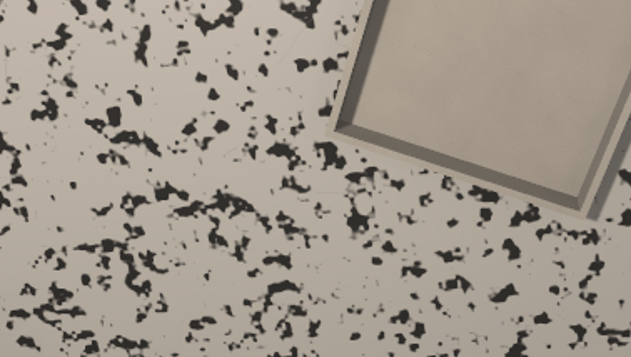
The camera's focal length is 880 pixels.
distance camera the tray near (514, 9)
13.9 inches.
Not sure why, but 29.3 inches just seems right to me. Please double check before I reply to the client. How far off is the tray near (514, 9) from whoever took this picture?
13.9 inches.
